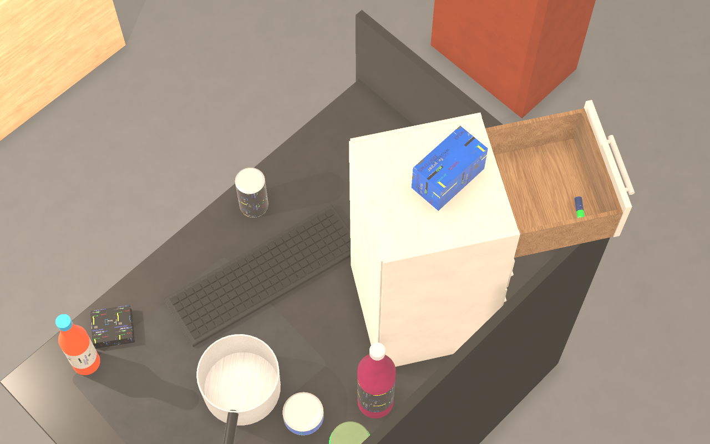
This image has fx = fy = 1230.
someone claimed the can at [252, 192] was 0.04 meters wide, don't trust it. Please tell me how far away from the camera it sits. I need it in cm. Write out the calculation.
Actual size ≈ 6.4 cm
Edge pixels: (237, 194), (266, 190)
Size in the image = √((266 − 237)² + (194 − 190)²) = 29 px
Distance = focal length × actual size ÷ size in the image = 1230 × 6.4 ÷ 29 = 271.4 cm
